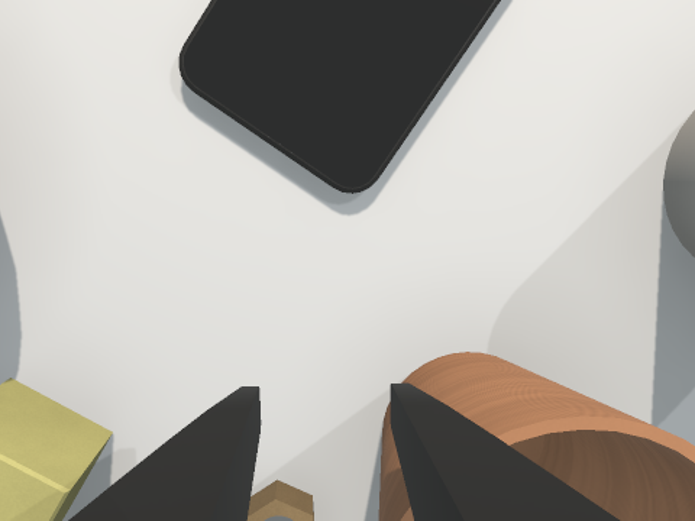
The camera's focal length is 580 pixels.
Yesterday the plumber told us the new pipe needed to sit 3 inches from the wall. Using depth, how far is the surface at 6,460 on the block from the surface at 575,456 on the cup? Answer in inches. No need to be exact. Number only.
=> 7
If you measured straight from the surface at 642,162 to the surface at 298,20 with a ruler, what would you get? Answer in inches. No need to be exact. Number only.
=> 5
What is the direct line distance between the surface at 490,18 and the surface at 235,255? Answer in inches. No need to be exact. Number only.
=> 5
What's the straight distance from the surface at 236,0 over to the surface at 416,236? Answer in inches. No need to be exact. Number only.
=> 4
